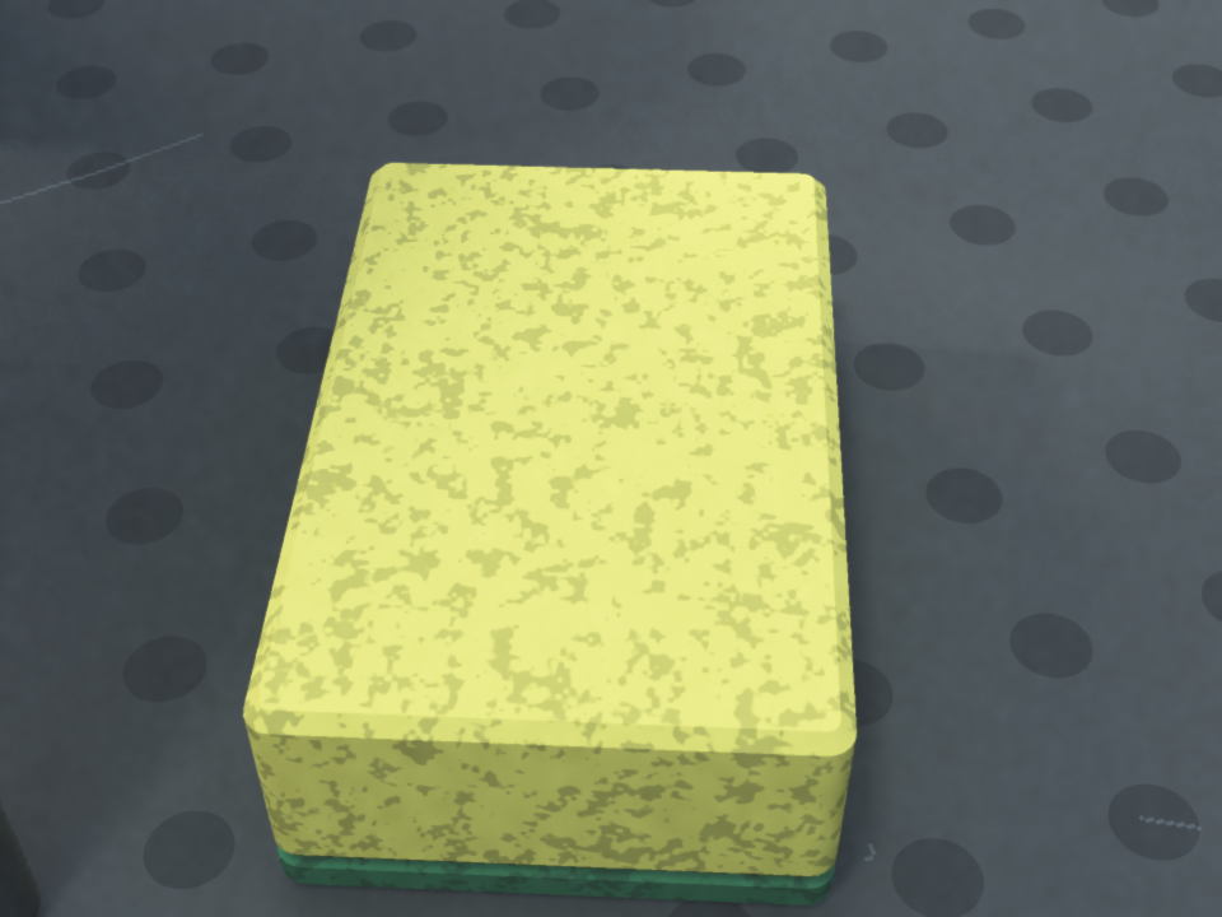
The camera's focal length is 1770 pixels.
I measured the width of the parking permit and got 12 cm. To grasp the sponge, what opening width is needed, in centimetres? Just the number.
7.1
